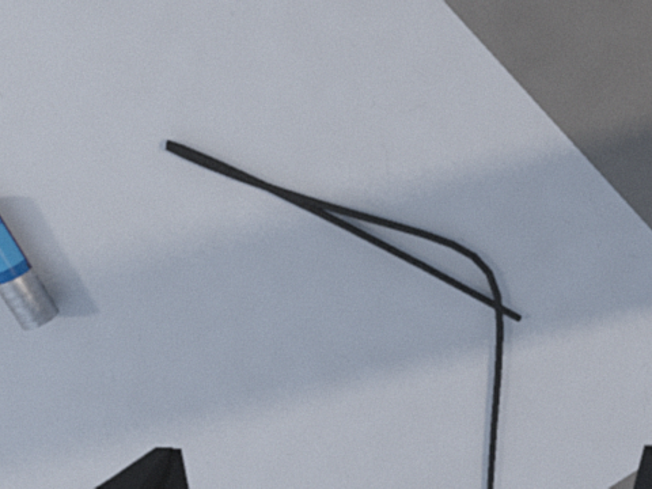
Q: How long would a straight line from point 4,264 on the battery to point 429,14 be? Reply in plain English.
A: roughly 0.174 metres
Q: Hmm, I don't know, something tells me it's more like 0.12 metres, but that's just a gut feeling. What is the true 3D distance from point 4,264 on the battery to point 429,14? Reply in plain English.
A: Around 0.174 metres, point to point.
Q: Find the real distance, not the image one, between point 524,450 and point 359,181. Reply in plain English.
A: It comes to 0.154 metres.
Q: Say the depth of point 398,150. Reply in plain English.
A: Close to 0.197 metres.
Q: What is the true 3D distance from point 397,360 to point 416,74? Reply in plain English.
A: About 0.119 metres.
